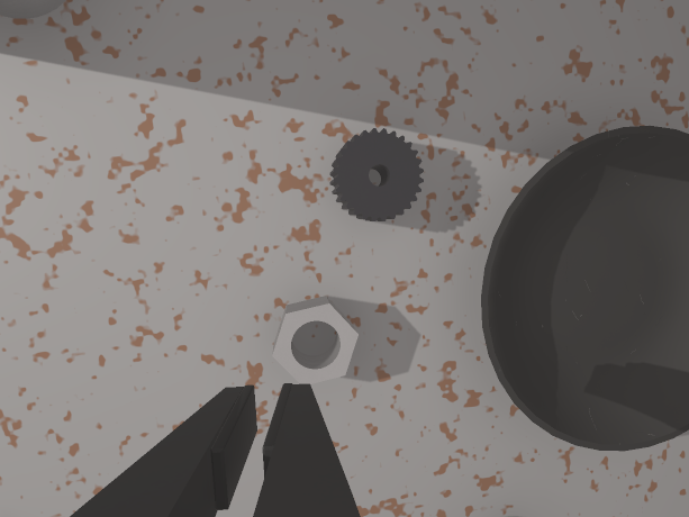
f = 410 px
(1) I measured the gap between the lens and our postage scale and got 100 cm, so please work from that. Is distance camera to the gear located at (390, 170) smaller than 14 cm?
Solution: No.
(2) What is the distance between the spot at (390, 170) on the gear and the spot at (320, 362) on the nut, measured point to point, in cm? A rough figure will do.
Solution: 9 cm.
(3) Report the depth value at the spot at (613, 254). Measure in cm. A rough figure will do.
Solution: 20 cm.
